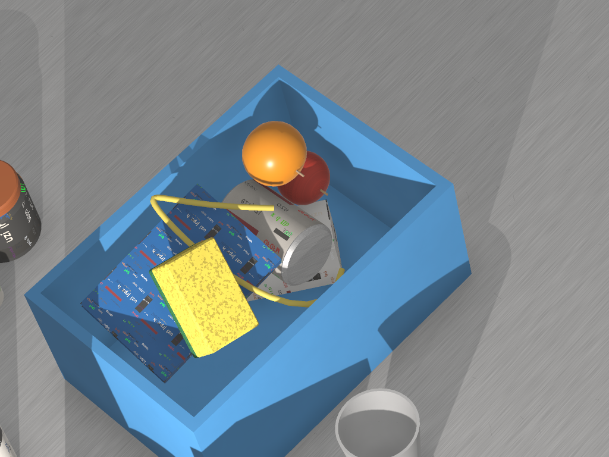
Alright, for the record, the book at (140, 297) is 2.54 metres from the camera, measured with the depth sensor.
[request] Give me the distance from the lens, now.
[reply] 2.54 metres
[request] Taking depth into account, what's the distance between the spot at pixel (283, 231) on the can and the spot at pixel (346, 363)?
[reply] roughly 0.15 metres
